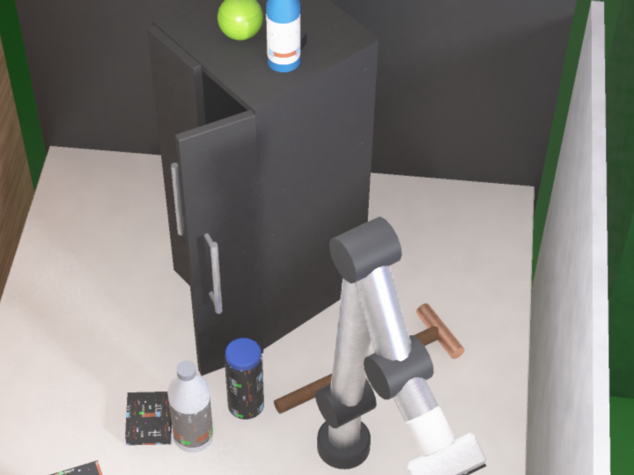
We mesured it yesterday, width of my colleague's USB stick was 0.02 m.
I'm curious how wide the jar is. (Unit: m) 0.06
